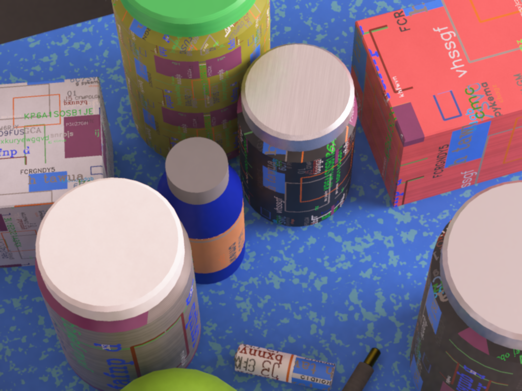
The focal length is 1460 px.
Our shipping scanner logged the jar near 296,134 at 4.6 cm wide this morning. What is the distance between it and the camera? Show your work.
Physical span ~ 4.6 cm (from the question)
Edges: (238, 135), (355, 135)
Span in the image = 355 - 238 = 117 px
Depth = focal length * physical span / span in the image = 1460 * 4.6 / 117 = 57.4 cm
